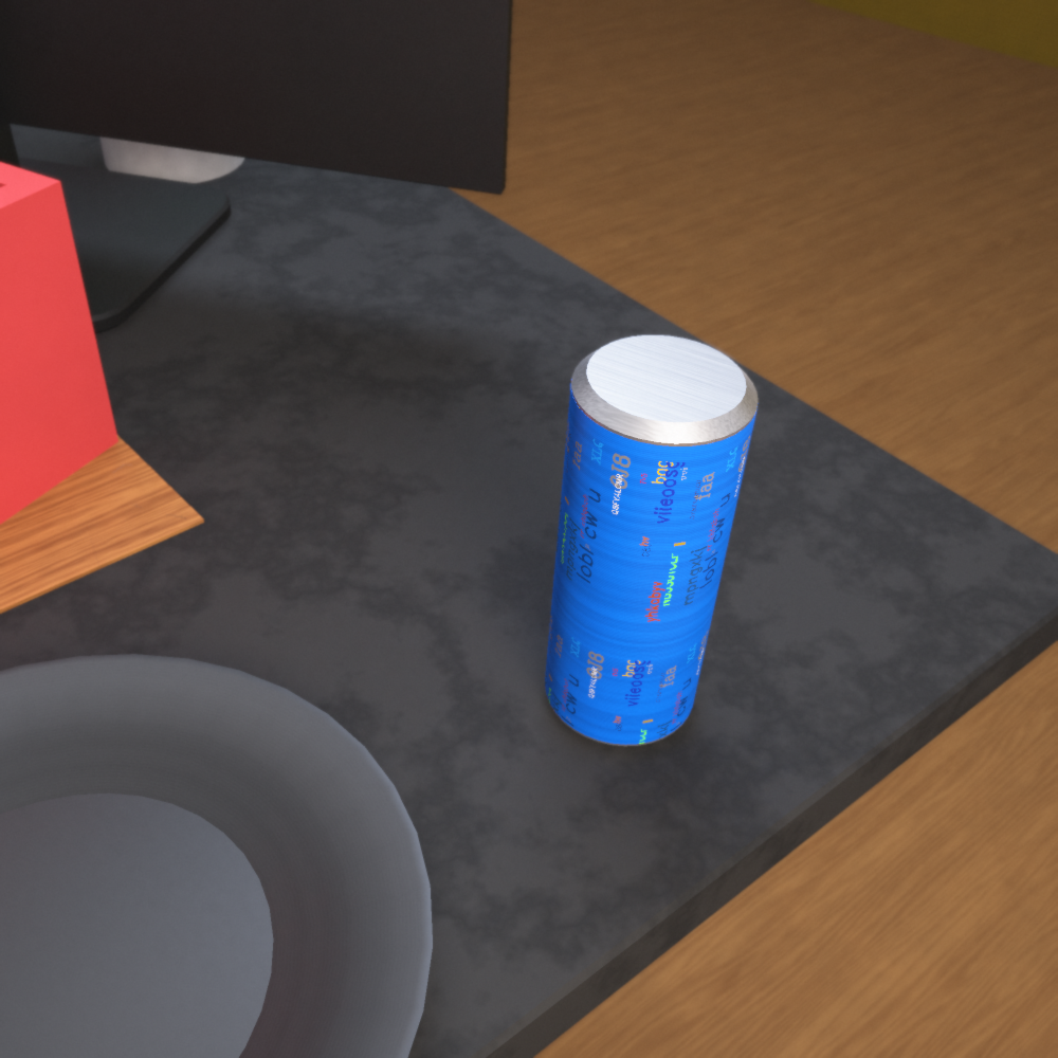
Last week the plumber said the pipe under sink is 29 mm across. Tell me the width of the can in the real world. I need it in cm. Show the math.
Depth ≈ 34.4 cm
Opposite edges: (559, 522), (723, 558)
Apparent span = √((723 - 559)² + (558 - 522)²) = 168 px
Focal length ≈ 1140 px
Physical span = depth × apparent span / focal length = 34.4 × 168 / 1140 = 5.1 cm
